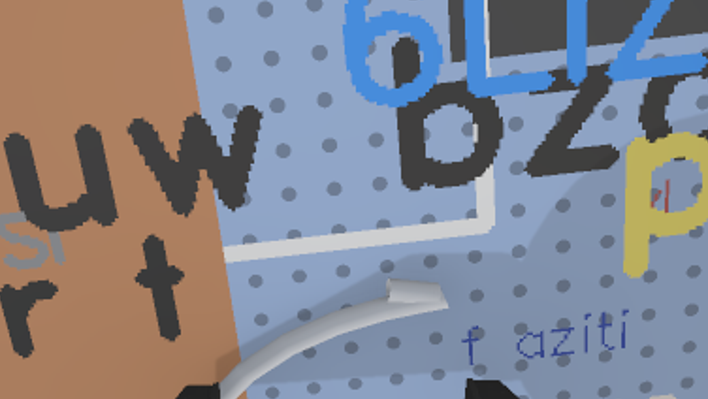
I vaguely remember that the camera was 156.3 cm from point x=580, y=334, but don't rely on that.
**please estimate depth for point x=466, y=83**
12.7 cm

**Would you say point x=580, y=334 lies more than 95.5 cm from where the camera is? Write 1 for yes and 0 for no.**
0

